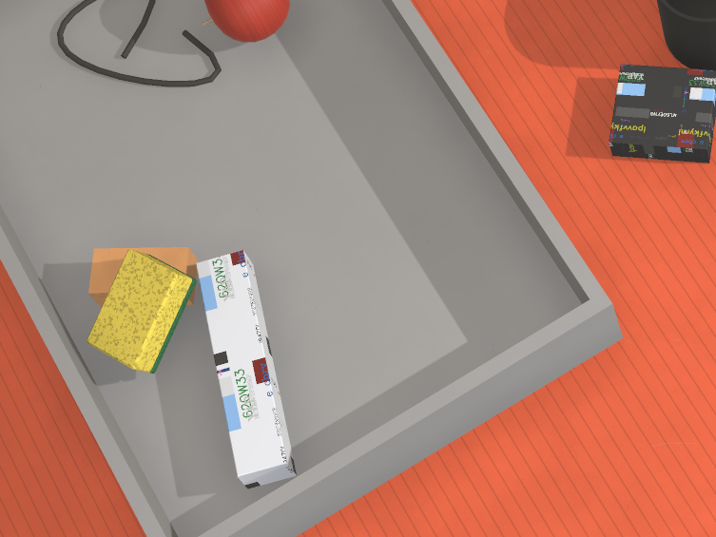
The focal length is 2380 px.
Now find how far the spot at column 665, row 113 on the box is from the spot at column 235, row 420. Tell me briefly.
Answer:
Close to 0.43 m.
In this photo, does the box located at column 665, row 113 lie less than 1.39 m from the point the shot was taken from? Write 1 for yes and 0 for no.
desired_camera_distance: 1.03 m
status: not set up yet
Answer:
0
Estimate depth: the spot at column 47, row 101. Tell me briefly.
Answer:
Estimated at 2.09 m.
